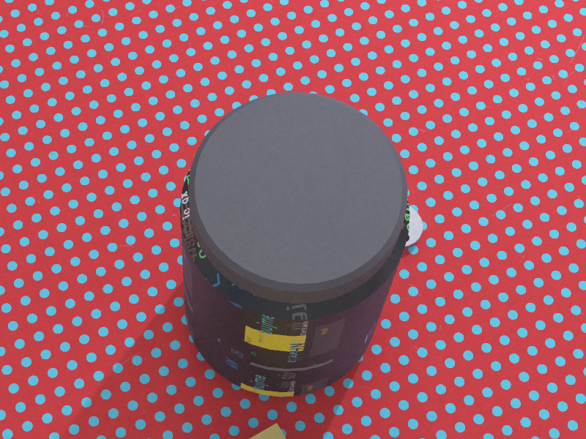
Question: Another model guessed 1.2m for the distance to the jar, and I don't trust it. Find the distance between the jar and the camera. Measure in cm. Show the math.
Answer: Real span ≈ 7.4 cm
Opposite edges: (182, 244), (405, 244)
Span in the image = 405 − 182 = 223 px
Focal length ≈ 1320 px
Distance = focal length × real span / span in the image = 1320 × 7.4 / 223 = 43.8 cm
